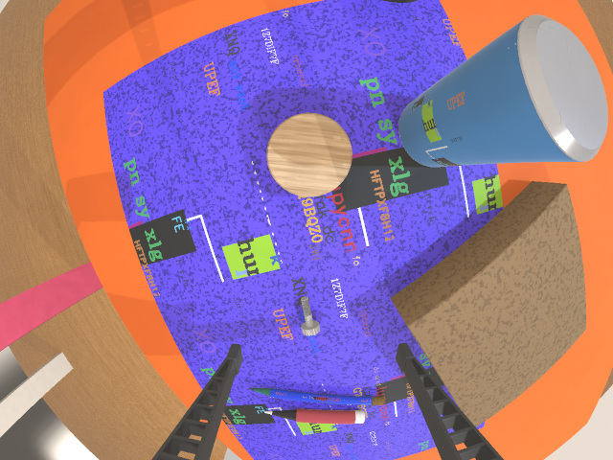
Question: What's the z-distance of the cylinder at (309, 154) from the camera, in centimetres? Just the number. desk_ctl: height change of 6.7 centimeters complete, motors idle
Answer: 15.4

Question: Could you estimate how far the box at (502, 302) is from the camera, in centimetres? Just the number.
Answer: 14.8

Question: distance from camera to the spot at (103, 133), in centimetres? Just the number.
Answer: 17.8

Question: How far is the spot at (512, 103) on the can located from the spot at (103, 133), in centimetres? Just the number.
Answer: 28.4

